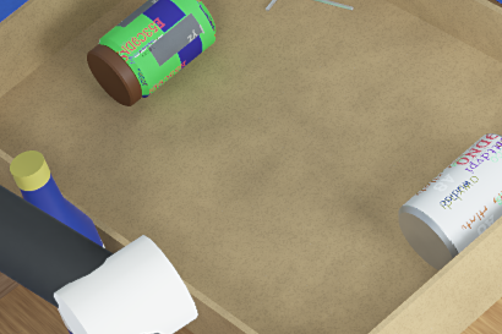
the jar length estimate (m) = 0.12
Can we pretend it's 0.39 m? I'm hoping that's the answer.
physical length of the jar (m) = 0.12
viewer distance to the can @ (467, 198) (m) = 2.05
